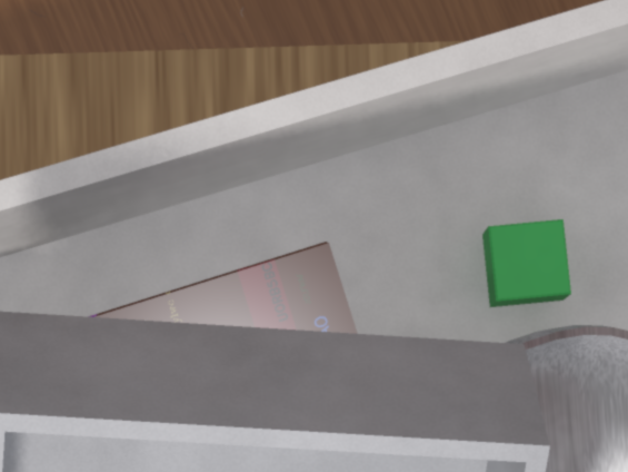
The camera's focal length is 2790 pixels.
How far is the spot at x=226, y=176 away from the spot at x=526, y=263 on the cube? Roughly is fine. 0.11 metres.
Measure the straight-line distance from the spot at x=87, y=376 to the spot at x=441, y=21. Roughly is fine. 0.3 metres.
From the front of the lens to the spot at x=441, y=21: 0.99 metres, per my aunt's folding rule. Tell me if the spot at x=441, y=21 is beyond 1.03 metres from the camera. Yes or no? No.
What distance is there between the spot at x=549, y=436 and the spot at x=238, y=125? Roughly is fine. 0.14 metres.
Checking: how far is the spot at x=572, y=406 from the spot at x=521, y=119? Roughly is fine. 0.14 metres.
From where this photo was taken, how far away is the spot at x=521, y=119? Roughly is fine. 0.98 metres.
